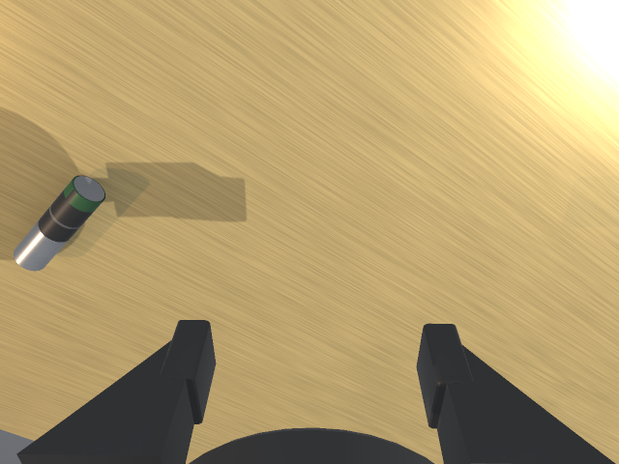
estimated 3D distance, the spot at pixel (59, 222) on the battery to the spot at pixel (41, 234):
1 centimeter
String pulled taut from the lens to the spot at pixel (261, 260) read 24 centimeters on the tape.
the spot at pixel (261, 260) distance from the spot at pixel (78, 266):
9 centimeters
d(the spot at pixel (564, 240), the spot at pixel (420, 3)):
13 centimeters
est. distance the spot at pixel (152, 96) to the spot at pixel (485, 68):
13 centimeters
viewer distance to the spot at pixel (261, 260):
24 centimeters
